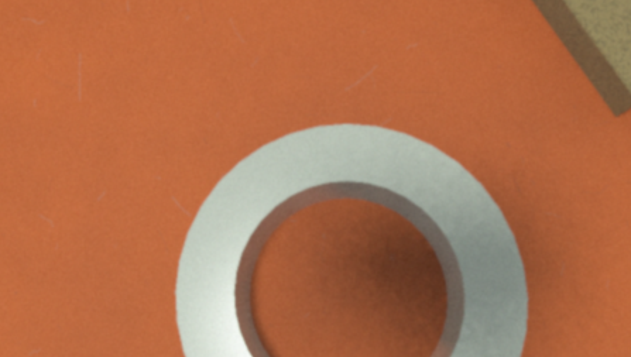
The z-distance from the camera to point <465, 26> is 35 centimeters.
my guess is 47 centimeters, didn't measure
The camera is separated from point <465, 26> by 35 centimeters.
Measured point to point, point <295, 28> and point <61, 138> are 11 centimeters apart.
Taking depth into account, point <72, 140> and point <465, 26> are 17 centimeters apart.
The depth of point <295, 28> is 35 centimeters.
